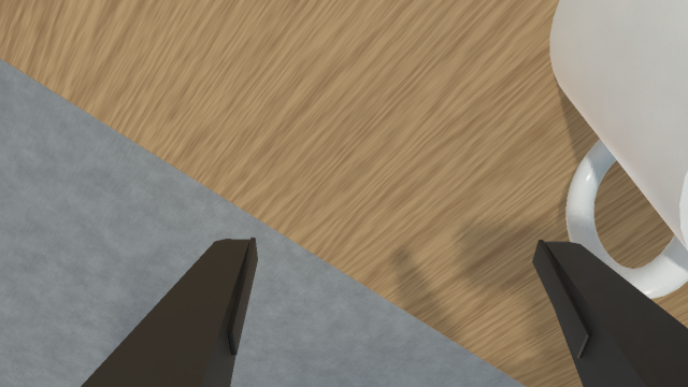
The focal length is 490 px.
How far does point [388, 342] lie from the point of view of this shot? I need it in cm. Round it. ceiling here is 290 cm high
167 cm
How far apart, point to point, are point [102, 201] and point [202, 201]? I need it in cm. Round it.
29 cm
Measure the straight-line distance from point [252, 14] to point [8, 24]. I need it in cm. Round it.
10 cm
